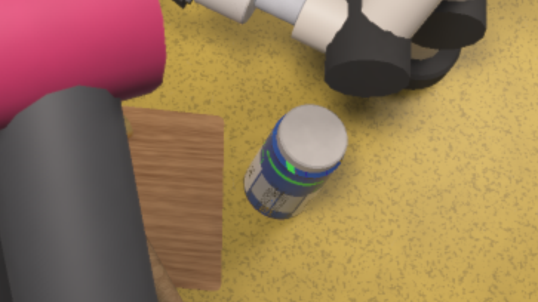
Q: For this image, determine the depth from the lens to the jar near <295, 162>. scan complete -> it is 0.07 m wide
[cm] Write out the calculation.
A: Real size ≈ 7.0 cm (as stated)
Edges: (266, 139), (324, 183)
Size in pixels = √((324 − 266)² + (183 − 139)²) = 73 px
Focal length ≈ 1570 px
Distance from the camera = focal length × real size / size in pixels = 1570 × 7.0 / 73 = 150.5 cm
